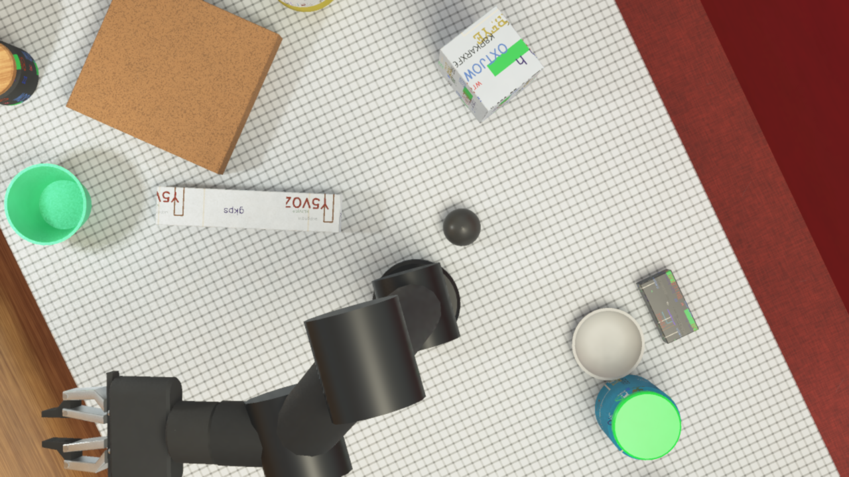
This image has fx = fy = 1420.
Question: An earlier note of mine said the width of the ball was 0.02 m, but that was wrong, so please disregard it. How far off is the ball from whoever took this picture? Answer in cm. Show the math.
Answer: True size ≈ 4.1 cm
Edges: (443, 227), (480, 227)
Size in the image = 480 - 443 = 37 px
Depth = focal length * true size / size in the image = 1420 * 4.1 / 37 = 157.4 cm
